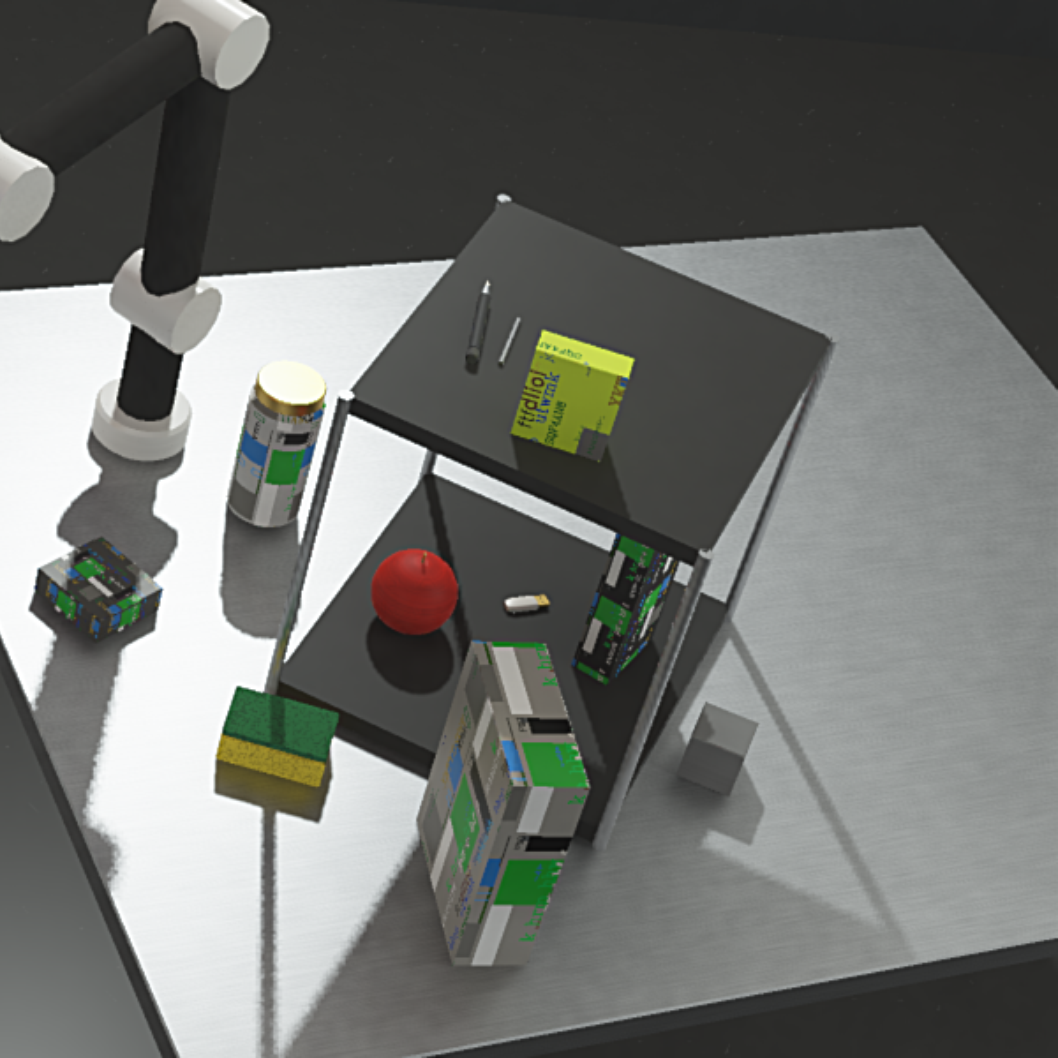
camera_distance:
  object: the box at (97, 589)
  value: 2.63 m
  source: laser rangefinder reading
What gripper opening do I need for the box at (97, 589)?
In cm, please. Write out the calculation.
Distance from the camera ≈ 263.0 cm, as given
Opposite edges: (60, 556), (136, 621)
Apparent size = sqrt((136 - 60)^2 + (621 - 556)^2) = 100 px
Focal length ≈ 3030 px
Actual size = distance from the camera * apparent size / focal length = 263.0 * 100 / 3030 = 8.7 cm
